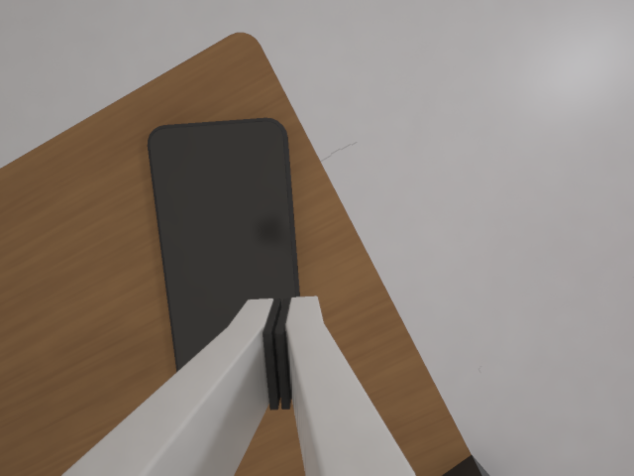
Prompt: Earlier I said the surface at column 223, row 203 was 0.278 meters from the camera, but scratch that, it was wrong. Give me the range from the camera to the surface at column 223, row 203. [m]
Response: In camera coordinates, the surface at column 223, row 203 has a depth of 0.214 meters.

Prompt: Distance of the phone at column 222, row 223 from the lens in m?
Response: The camera is separated from the phone at column 222, row 223 by 0.216 meters.

